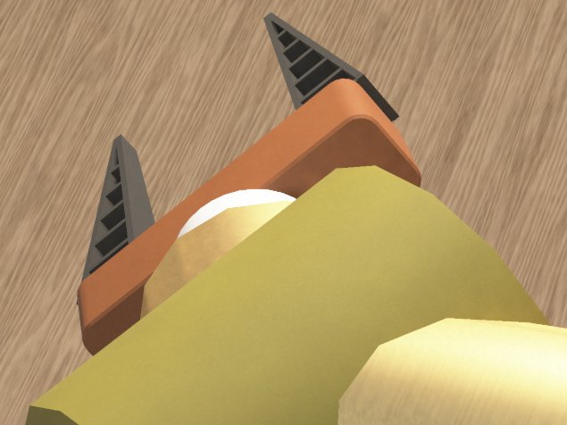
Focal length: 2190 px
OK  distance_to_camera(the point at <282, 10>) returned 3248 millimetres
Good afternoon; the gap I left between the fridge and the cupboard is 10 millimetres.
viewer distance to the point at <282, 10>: 3248 millimetres
